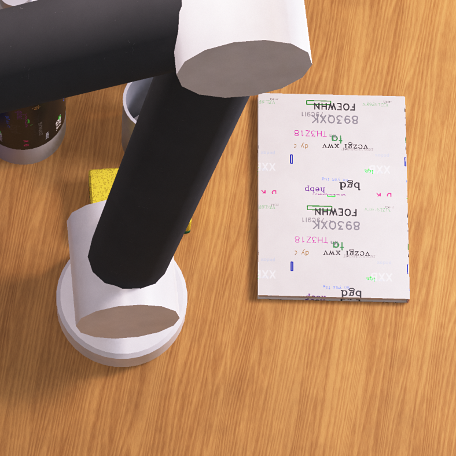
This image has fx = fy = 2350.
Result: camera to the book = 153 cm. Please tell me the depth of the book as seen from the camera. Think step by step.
Depth ≈ 153.0 cm (your figure)
So the depth is 153.0 cm.
